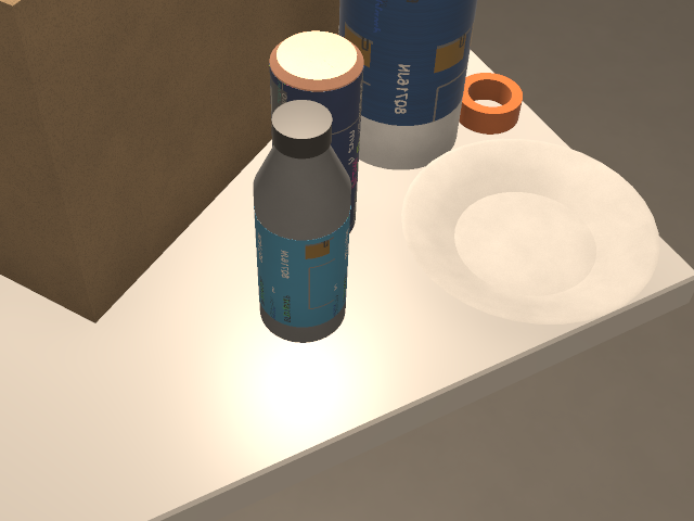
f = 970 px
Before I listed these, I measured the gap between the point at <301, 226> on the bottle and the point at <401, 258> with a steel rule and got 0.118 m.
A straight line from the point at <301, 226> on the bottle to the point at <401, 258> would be 0.118 m long.
